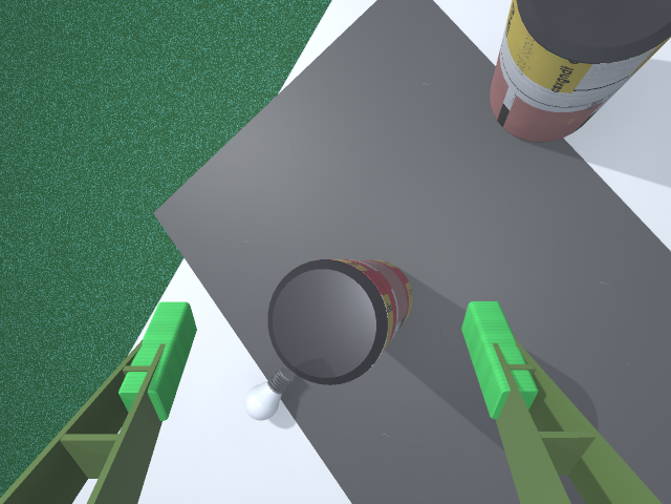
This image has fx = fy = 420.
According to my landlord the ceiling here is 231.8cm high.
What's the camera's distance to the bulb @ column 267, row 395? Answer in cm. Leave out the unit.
30.1

